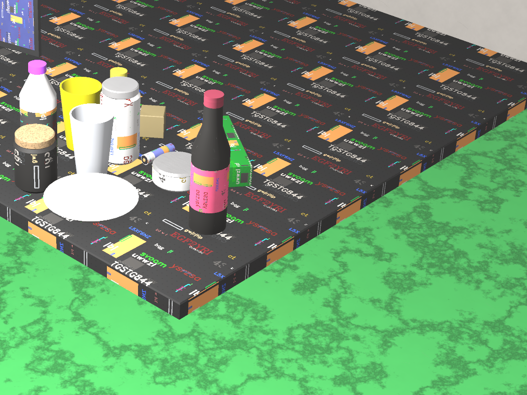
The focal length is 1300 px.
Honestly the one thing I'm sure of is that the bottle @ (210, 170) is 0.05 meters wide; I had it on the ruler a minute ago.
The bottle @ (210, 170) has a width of 0.05 meters.
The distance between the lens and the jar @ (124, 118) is 1.86 meters.
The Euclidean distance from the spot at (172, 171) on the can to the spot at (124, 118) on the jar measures 0.11 meters.
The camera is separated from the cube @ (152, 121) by 1.96 meters.
